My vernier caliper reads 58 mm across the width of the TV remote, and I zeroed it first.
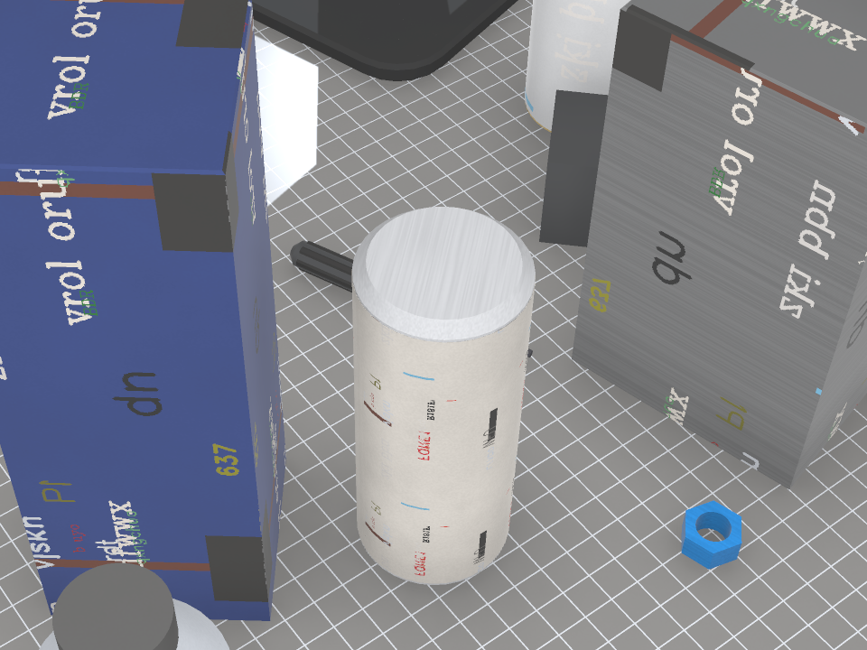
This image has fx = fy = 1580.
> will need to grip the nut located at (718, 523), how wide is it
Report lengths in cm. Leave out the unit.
2
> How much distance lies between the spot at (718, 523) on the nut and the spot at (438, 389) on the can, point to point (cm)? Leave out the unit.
14.7
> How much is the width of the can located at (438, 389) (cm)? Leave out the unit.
5.1
